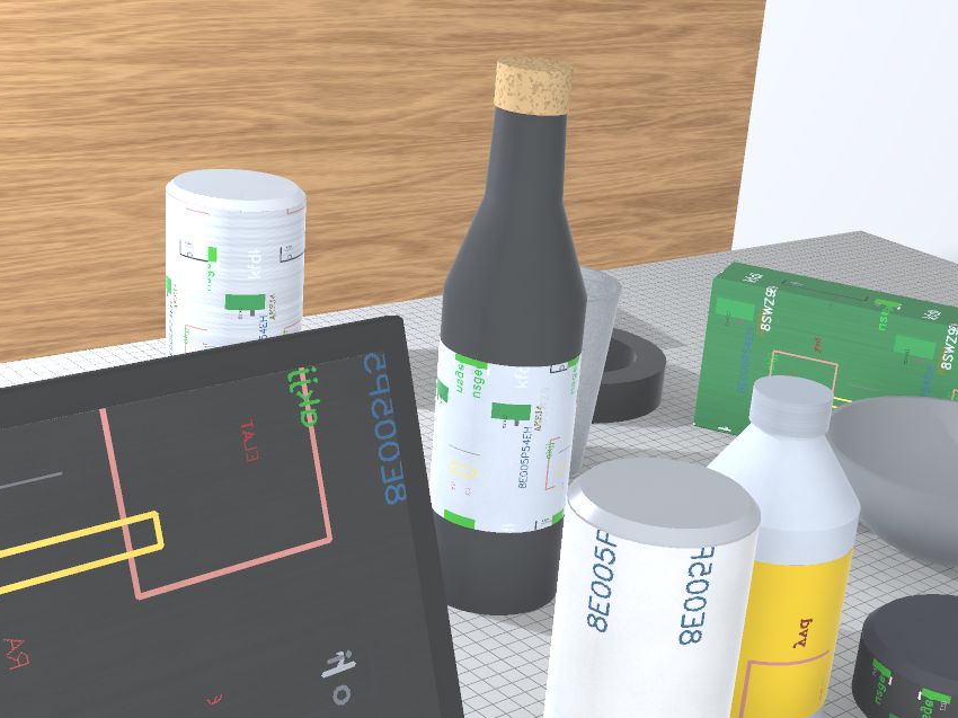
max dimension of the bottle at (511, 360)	235 mm
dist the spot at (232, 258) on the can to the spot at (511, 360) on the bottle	275 mm
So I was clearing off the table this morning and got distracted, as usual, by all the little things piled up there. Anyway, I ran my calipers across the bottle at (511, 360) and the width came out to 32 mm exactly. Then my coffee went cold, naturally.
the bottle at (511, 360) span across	32 mm
